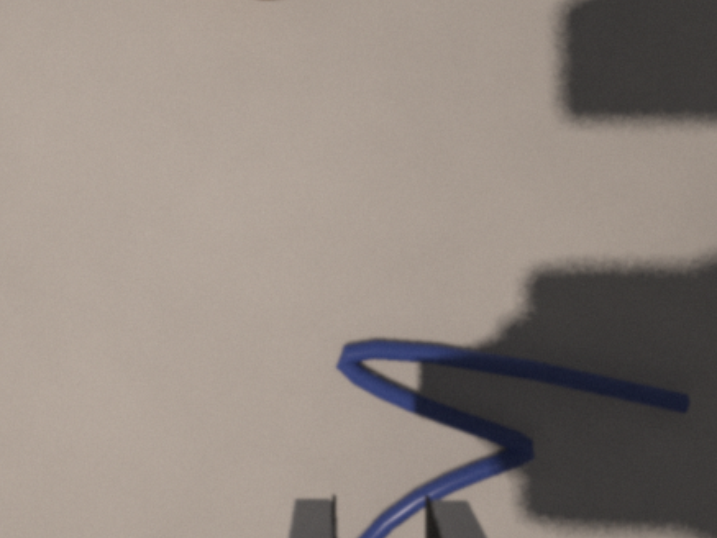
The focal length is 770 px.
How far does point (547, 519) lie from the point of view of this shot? 23.7 centimeters
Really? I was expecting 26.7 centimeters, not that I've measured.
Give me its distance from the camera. 23.7 centimeters
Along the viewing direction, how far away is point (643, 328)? 23 centimeters
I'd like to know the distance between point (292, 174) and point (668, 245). 10.8 centimeters
